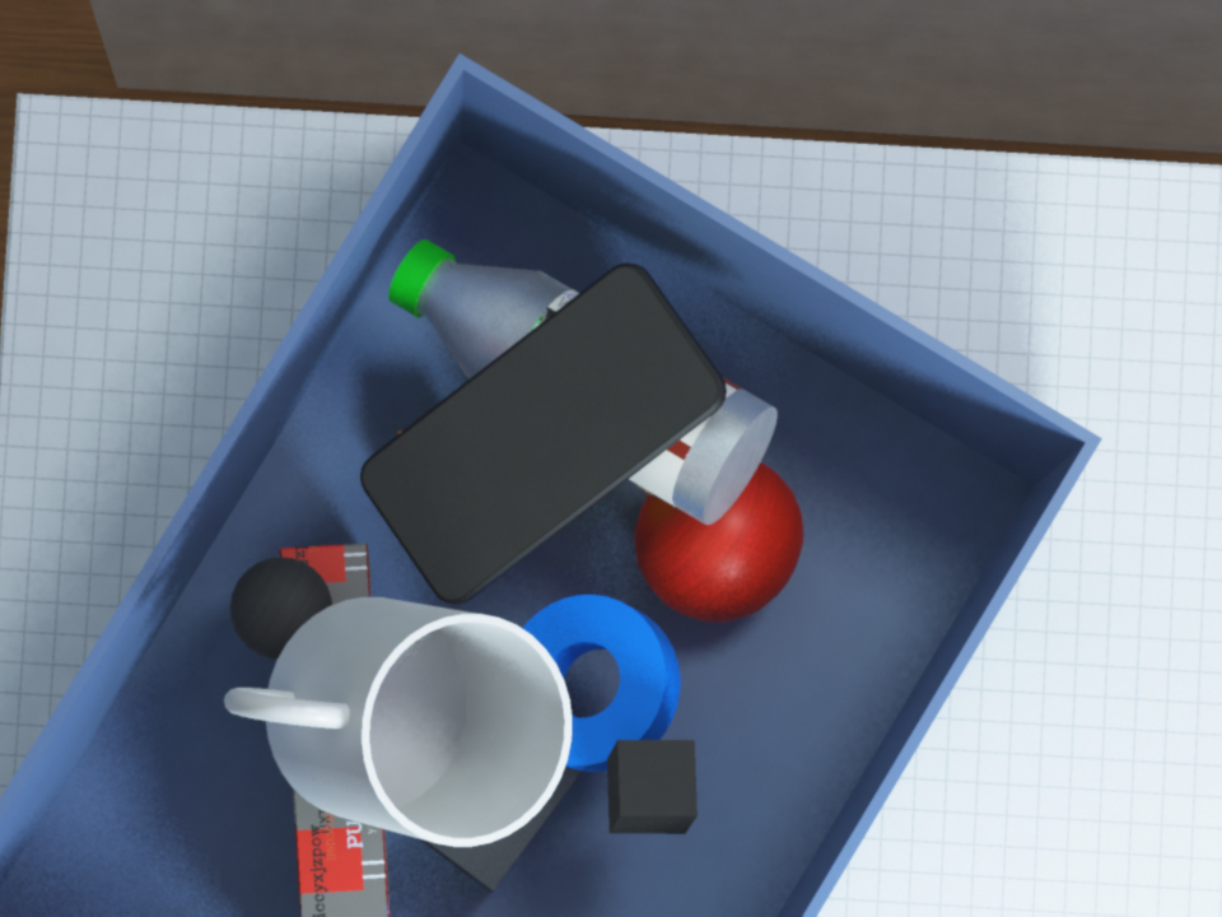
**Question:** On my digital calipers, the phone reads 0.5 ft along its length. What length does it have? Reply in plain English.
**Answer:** It's 0.5 ft long.

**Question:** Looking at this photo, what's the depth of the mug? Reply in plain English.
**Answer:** The depth is 6.9 ft.

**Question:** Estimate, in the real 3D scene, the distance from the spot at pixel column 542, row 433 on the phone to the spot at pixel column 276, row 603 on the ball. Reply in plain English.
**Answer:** It comes to 0.4 ft.

